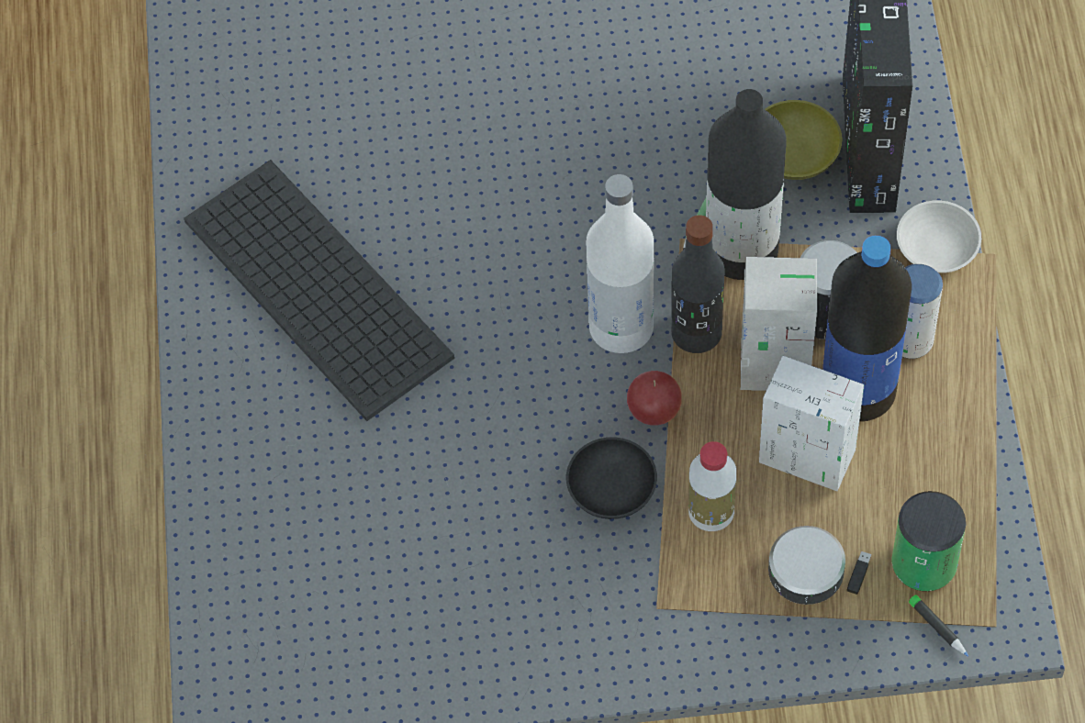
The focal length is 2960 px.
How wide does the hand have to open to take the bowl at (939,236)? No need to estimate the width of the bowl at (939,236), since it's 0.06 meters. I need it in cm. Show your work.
True size ≈ 6.0 cm (from the question)
So the width is 6.0 cm.
